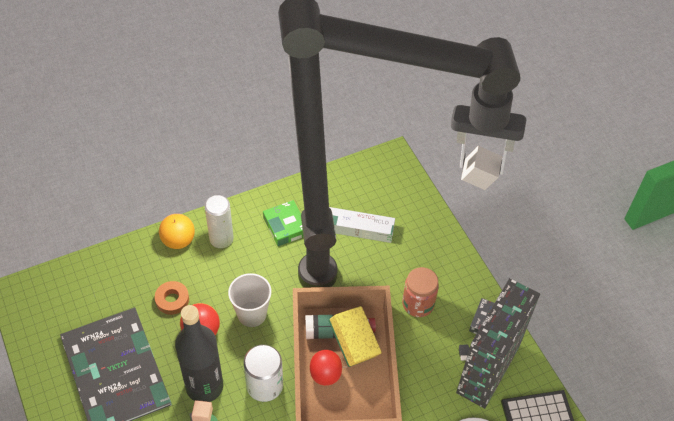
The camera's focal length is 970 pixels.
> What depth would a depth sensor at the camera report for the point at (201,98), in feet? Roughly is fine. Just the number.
11
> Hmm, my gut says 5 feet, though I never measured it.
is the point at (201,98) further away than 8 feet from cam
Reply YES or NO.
YES.
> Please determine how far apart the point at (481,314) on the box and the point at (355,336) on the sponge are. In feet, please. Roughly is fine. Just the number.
1
